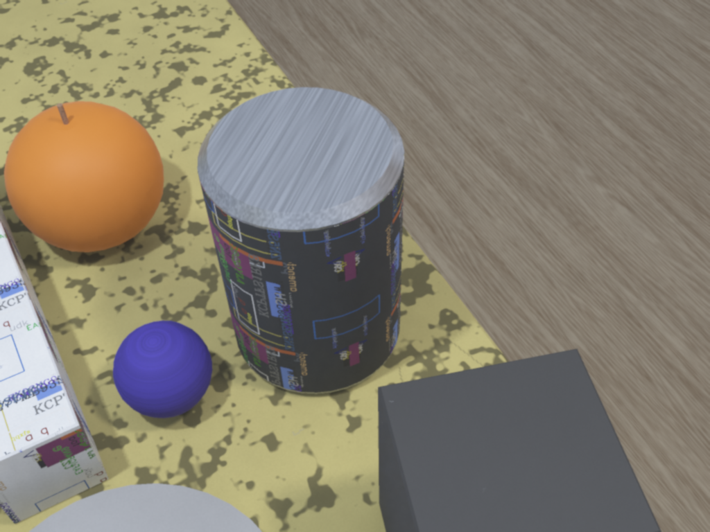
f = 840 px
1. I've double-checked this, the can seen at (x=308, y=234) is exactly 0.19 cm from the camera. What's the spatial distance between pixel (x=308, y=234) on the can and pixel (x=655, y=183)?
Approximately 119.2 cm.
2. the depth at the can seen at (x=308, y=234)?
Roughly 28 cm. The 0.19 cm figure must have the wrong number or unit.
